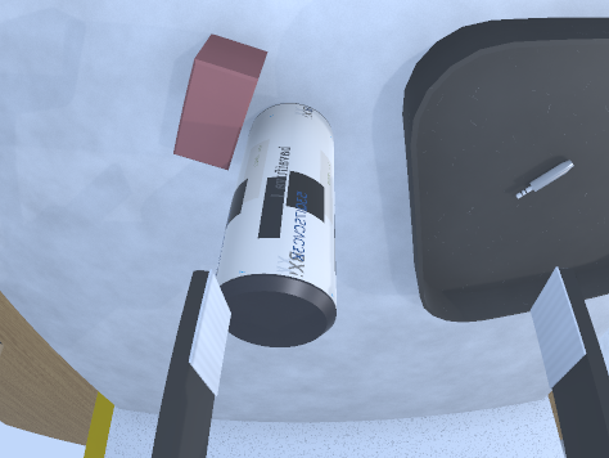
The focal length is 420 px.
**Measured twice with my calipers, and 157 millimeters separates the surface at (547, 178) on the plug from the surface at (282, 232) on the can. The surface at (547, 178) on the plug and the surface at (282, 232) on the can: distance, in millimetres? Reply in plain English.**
I get 157 millimeters.

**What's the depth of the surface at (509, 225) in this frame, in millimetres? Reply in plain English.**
Depth: 234 millimeters.

